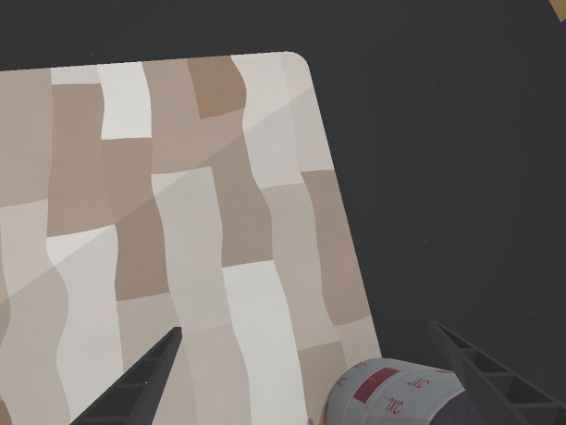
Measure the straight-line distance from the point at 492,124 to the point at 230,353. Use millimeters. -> 255
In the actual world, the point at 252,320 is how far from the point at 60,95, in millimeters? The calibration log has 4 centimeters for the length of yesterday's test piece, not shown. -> 184
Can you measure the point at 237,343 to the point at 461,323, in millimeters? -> 146
